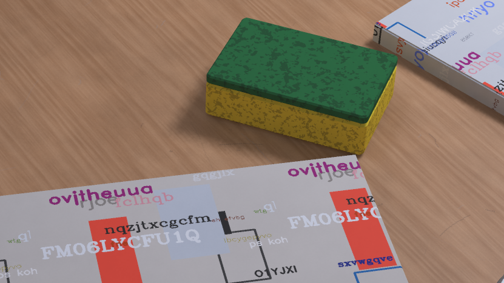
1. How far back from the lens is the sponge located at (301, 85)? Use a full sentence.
The range from the camera to the sponge located at (301, 85) is 37.1 inches.
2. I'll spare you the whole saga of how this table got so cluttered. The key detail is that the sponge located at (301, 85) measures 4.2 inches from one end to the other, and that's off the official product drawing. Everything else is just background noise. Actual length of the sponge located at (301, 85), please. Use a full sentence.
The overall length of the sponge located at (301, 85) works out to 4.2 inches.
